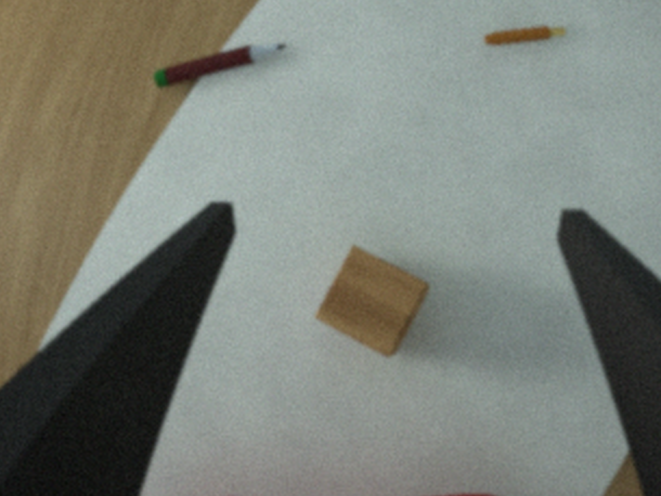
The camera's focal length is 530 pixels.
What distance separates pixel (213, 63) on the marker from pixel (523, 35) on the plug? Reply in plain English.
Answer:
195 millimetres
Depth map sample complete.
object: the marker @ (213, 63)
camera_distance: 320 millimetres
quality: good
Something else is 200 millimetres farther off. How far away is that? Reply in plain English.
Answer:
That would be 520 millimetres.
